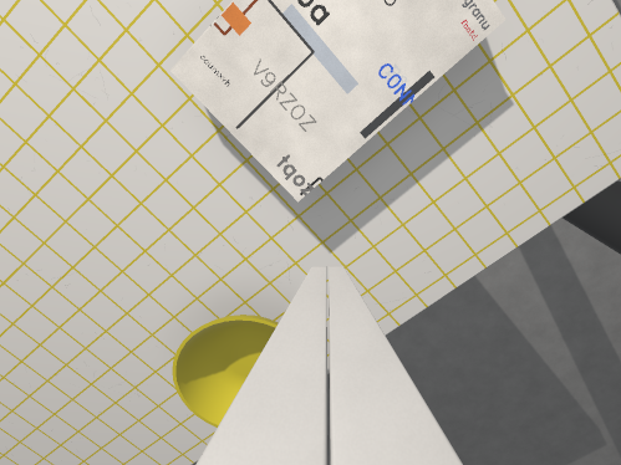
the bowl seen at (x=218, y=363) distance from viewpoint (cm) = 36.5
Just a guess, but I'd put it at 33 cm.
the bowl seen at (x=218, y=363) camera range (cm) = 36.5
